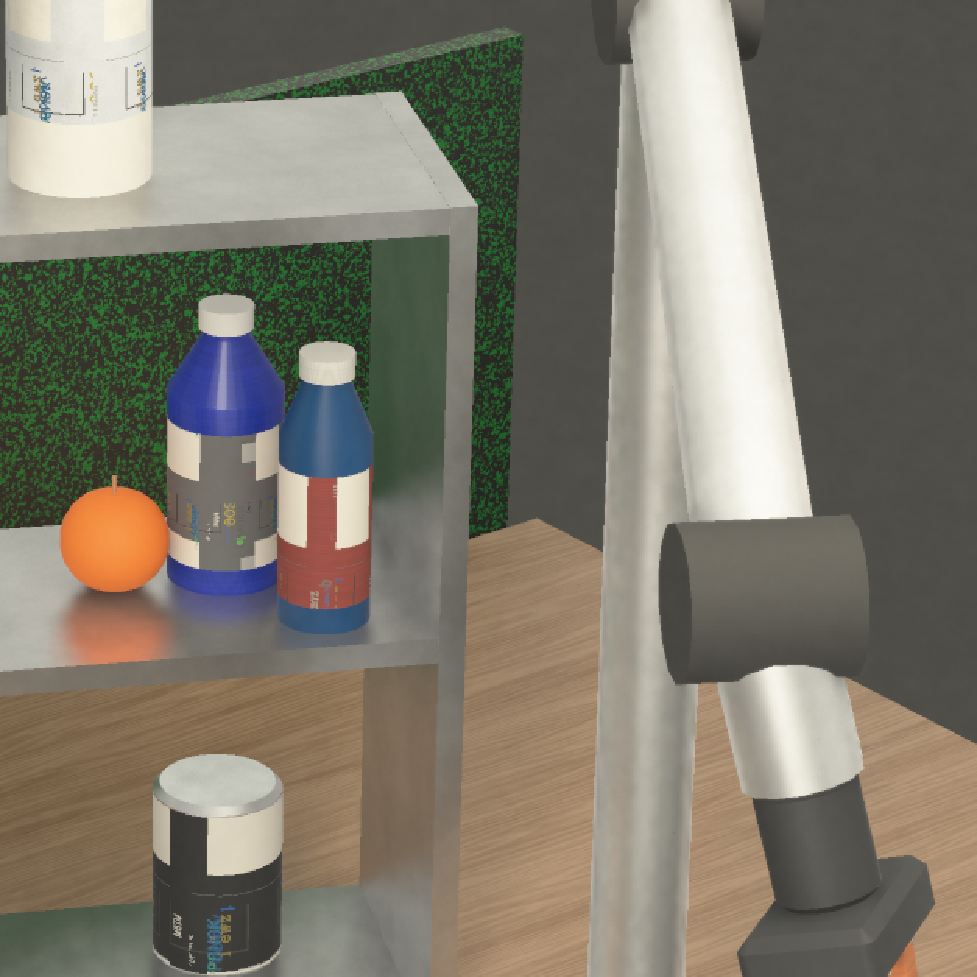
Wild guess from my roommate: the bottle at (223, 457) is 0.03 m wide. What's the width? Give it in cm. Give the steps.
Distance ≈ 269.2 cm
Edges: (167, 445), (278, 445)
Span in the image = 278 − 167 = 111 px
Focal length ≈ 4970 px
Actual span = distance × span in the image / focal length = 269.2 × 111 / 4970 = 6.0 cm
